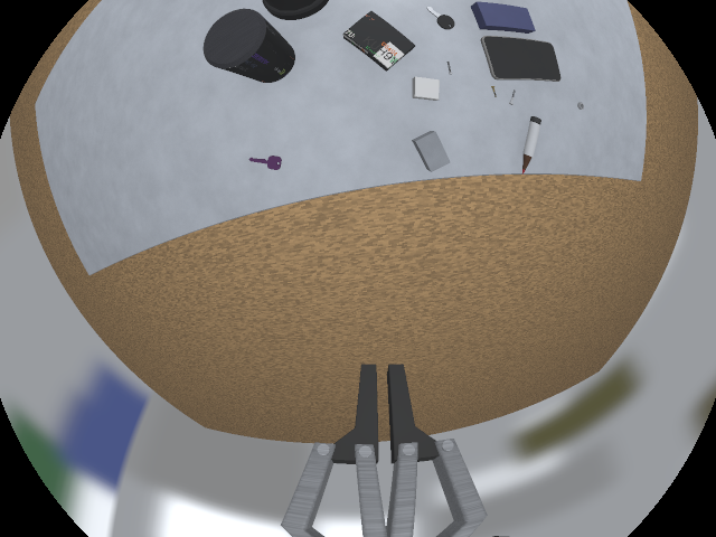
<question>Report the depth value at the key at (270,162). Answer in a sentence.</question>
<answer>The range from the camera to the key at (270,162) is 29.6 centimetres.</answer>
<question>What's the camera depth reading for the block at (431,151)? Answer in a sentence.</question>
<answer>The z-distance from the camera to the block at (431,151) is 27.3 centimetres.</answer>
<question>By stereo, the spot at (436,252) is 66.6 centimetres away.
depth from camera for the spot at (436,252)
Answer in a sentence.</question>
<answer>The scene depth at the spot at (436,252) is 66.6 centimetres.</answer>
